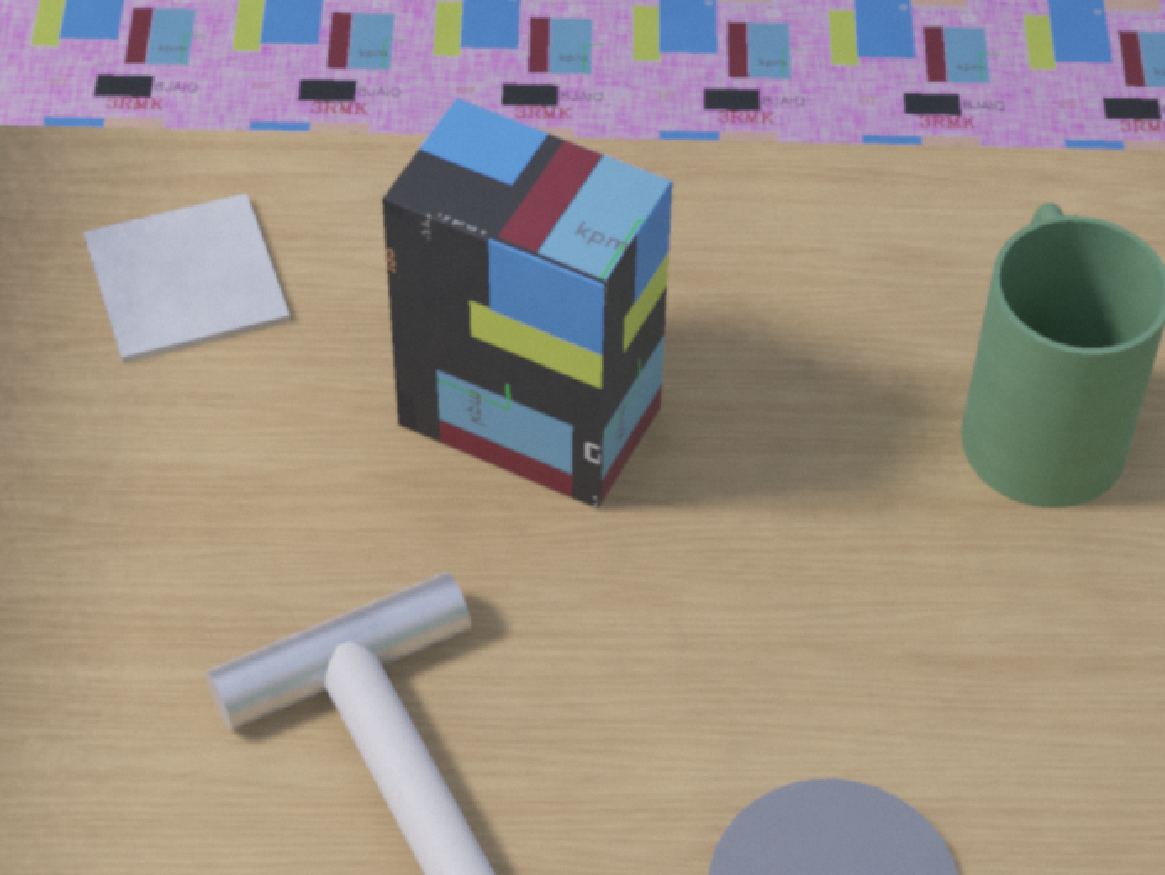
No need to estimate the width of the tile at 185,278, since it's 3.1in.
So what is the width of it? 3.1in
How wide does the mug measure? 2.9in
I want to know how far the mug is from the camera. 46.6in
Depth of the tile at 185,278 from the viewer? 51.4in
